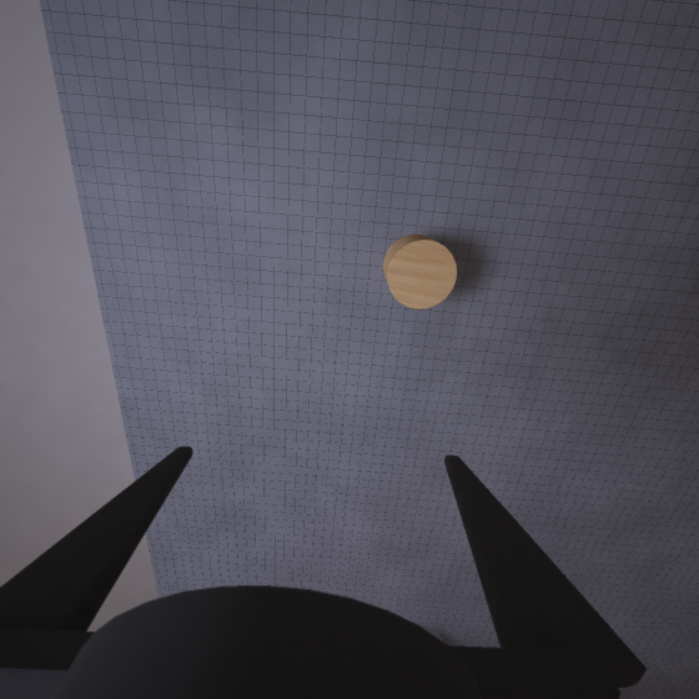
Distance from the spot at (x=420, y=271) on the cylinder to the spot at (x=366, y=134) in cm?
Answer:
Somewhere around 8.9 cm.
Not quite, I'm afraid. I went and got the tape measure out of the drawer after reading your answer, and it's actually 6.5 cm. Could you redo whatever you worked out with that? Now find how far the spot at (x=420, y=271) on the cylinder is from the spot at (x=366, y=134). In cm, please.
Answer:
The stated value is 6.5 cm.
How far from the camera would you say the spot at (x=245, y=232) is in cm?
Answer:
That's 17.3 cm.
